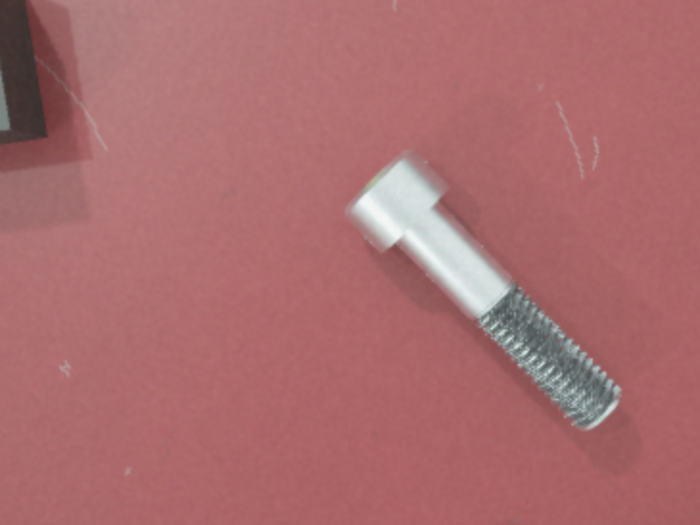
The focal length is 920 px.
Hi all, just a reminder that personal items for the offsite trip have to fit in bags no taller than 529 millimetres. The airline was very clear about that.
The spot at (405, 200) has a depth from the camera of 225 millimetres.
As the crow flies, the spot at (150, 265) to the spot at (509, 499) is 117 millimetres.
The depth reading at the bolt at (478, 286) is 230 millimetres.
